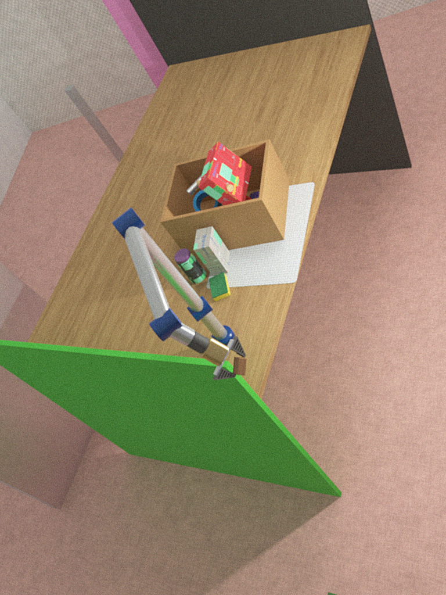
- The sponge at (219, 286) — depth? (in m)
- 2.2 m.
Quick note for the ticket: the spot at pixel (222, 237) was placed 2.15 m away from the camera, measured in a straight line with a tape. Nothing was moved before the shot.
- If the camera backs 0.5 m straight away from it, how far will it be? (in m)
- 2.65 m.
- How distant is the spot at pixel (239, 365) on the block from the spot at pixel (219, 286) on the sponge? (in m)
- 0.64 m.
